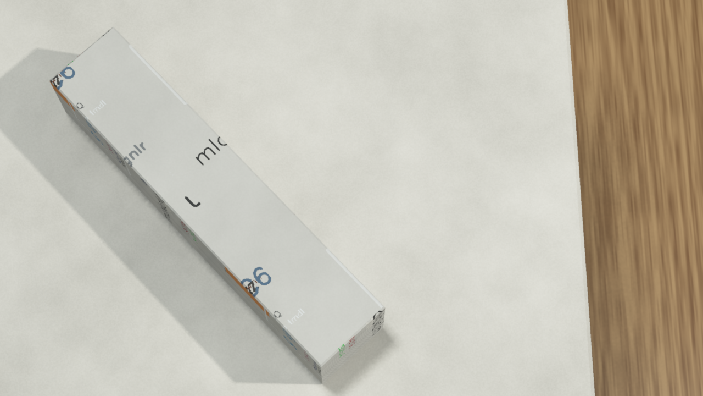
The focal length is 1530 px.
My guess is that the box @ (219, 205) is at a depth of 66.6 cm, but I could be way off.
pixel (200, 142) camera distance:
70.6 cm.
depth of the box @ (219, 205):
69.7 cm.
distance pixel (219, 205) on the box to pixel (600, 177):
104.6 cm.
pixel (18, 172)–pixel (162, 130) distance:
8.8 cm.
